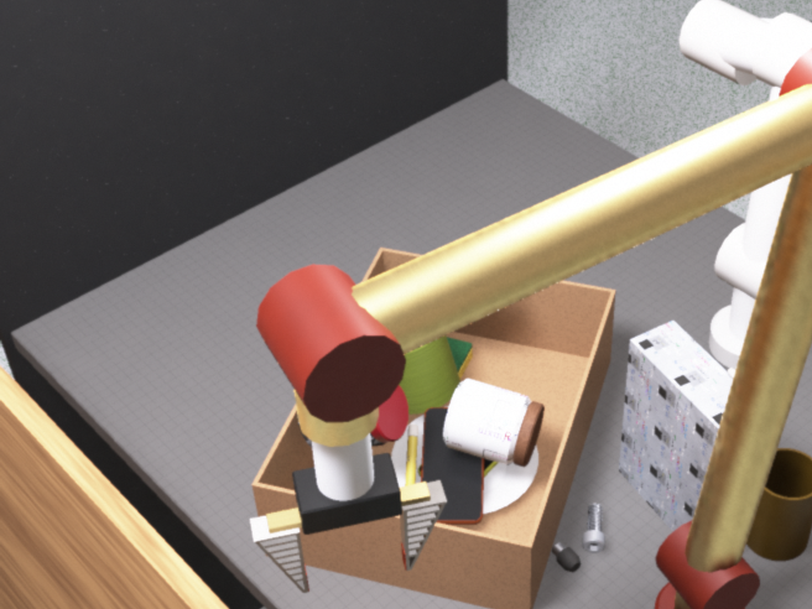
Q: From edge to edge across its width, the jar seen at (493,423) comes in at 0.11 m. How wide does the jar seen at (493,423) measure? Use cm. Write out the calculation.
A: Physical span = 11.0 cm (as stated)
Answer: 11.0 cm
